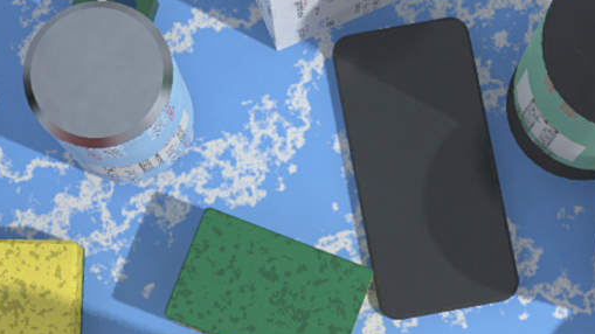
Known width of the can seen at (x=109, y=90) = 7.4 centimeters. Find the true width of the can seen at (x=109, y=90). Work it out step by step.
Physical span ≈ 7.4 cm (given)
No estimate is needed, so the answer is 7.4 cm.
